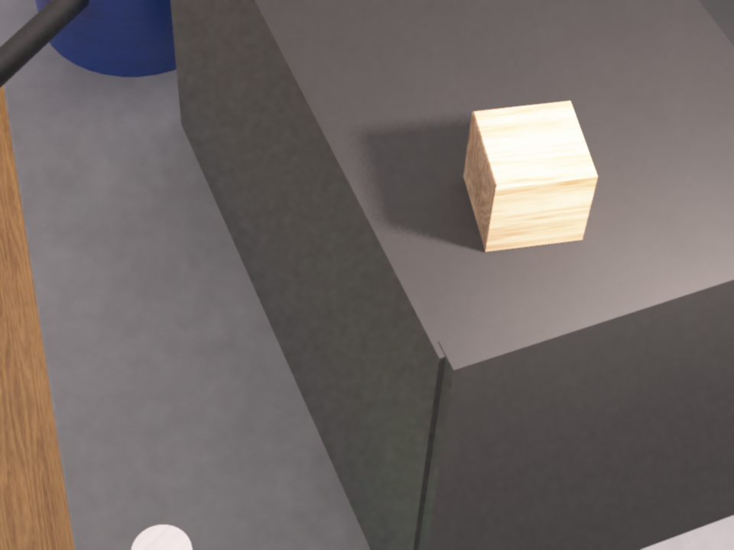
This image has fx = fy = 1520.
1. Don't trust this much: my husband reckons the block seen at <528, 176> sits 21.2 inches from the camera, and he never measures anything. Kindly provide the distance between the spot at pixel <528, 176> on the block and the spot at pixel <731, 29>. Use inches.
16.1 inches.
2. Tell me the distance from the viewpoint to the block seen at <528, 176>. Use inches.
28.9 inches.
